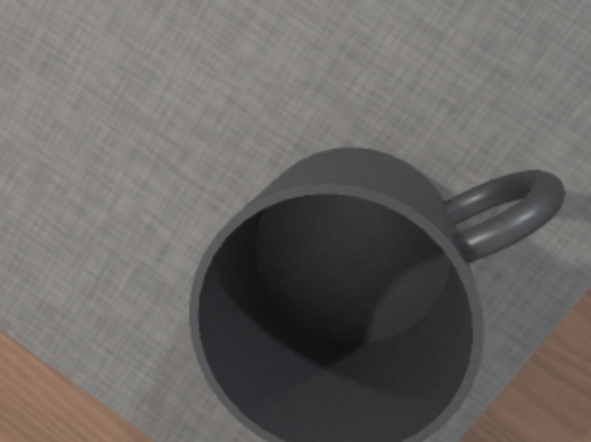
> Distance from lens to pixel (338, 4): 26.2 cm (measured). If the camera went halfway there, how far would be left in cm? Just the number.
13.1
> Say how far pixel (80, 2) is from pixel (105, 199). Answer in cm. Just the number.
8.8
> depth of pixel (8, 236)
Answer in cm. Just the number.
30.9
